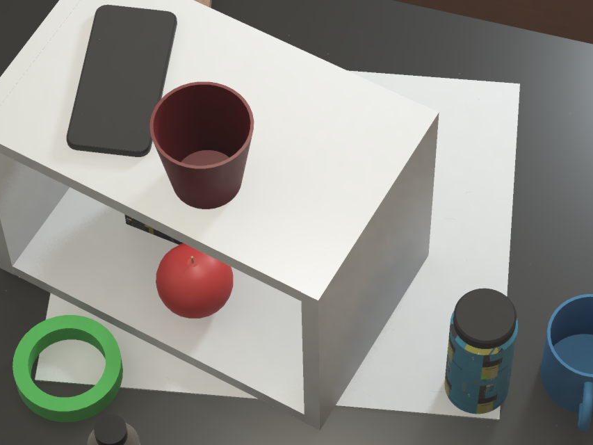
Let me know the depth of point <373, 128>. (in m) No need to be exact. 2m
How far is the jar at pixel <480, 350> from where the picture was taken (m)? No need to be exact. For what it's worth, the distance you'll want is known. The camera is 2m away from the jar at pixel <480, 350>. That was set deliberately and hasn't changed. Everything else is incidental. 2m
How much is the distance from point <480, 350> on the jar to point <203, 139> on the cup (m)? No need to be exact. 0.3m
